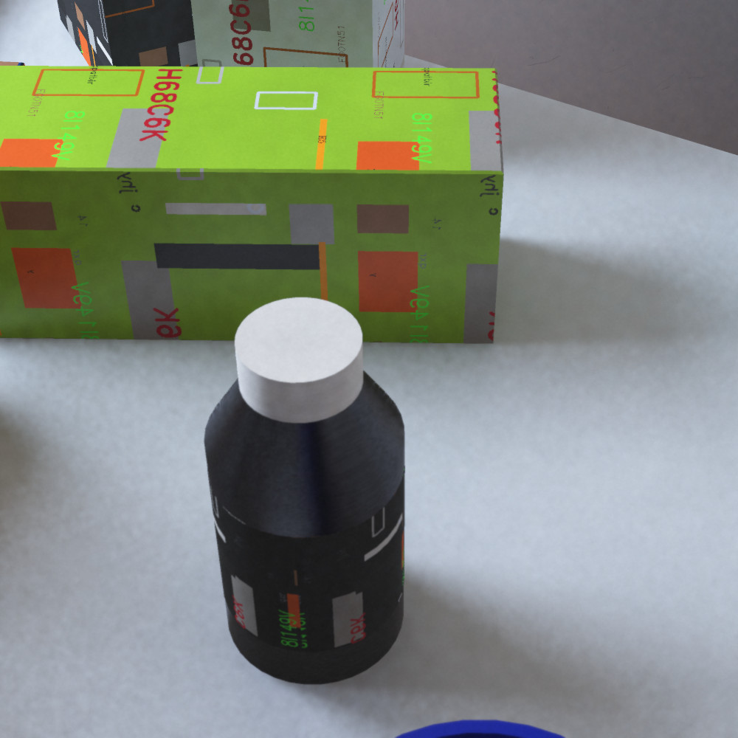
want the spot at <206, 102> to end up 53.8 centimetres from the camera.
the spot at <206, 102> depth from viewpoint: 46.5 centimetres
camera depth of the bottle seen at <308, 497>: 33.3 centimetres
